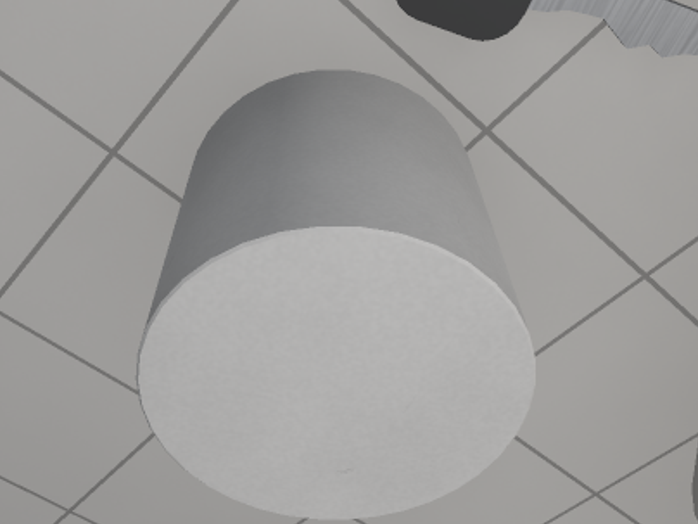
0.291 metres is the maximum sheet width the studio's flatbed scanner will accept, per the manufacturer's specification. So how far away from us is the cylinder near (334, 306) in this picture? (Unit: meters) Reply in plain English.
The depth is 0.092 m.
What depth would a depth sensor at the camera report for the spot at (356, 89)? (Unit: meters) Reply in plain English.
0.12 m.
